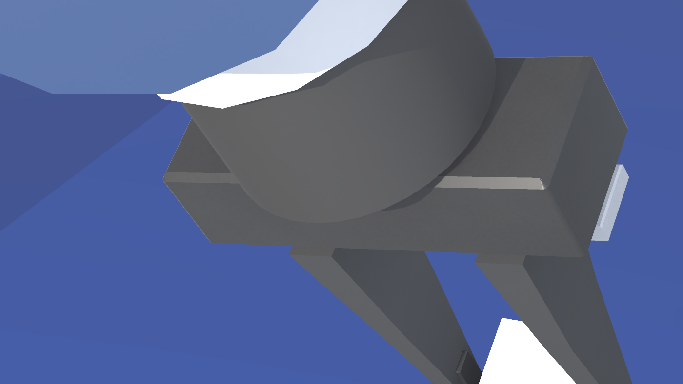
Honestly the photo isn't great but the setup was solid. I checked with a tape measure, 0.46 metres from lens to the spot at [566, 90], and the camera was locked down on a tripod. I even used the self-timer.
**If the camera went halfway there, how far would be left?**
0.23 metres

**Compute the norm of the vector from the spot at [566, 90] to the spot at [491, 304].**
Around 0.576 metres

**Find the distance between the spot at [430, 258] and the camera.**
Around 1.063 metres

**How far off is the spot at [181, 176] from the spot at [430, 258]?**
Around 0.572 metres

